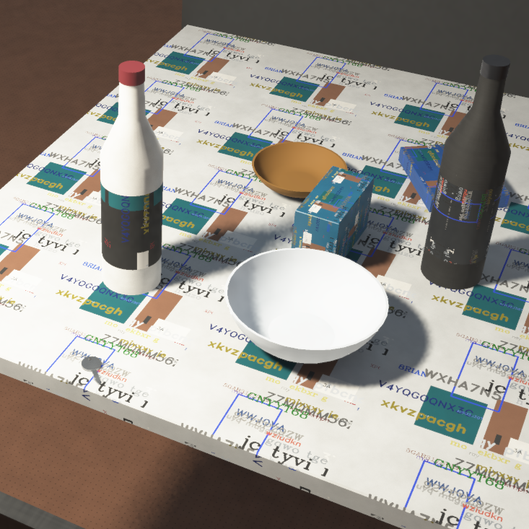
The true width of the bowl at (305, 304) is 18 cm.
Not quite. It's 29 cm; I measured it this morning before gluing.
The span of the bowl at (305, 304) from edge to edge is 29 cm.
